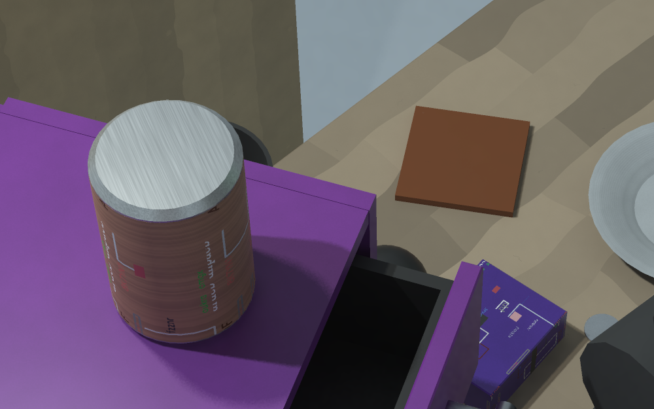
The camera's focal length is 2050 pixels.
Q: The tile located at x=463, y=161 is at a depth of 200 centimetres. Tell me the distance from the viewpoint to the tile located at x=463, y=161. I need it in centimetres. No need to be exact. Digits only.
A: 200
